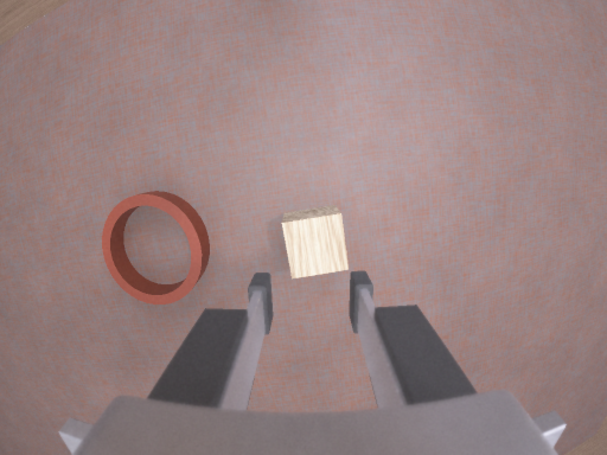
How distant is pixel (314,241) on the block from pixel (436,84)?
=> 168 mm.
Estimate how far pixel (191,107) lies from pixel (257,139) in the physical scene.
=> 62 mm.
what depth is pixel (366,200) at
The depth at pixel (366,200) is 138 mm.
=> 138 mm.
